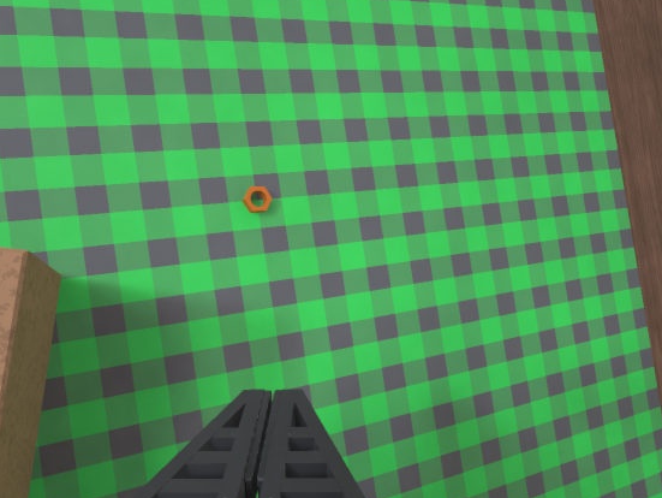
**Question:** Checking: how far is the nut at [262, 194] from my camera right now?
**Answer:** About 224 millimeters.

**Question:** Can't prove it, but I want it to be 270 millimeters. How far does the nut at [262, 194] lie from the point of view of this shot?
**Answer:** About 224 millimeters.

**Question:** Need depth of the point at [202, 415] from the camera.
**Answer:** About 209 millimeters.

